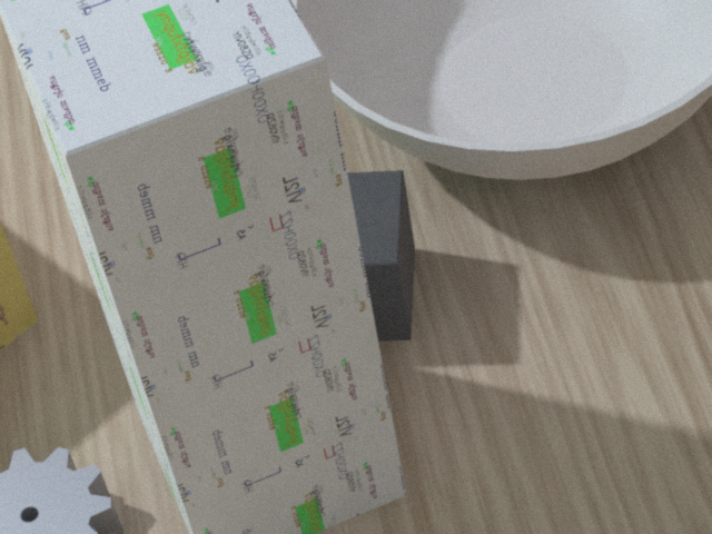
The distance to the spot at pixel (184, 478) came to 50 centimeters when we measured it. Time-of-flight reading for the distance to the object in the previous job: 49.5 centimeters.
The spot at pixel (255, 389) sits 48.6 centimeters from the camera.
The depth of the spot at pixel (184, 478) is 50 centimeters.
